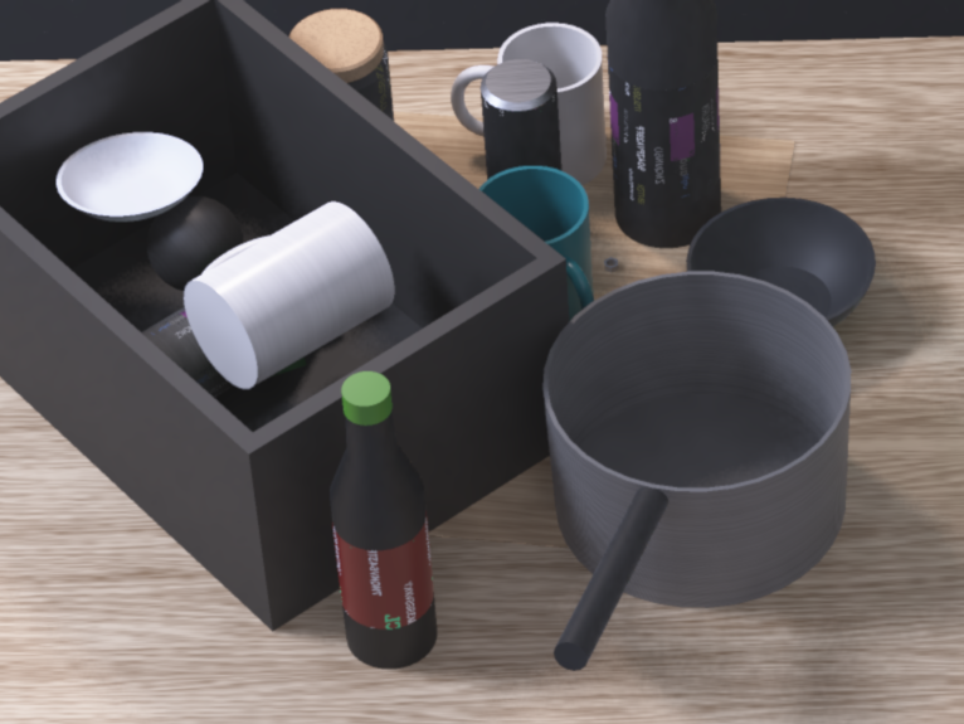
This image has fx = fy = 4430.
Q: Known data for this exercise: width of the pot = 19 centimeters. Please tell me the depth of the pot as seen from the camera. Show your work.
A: Real span ≈ 19.0 cm, as given
Opposite edges: (553, 474), (847, 462)
Span in pixels = √((847 - 553)² + (474 - 462)²) = 294 px
Depth = focal length × real span / span in pixels = 4430 × 19.0 / 294 = 286.3 cm
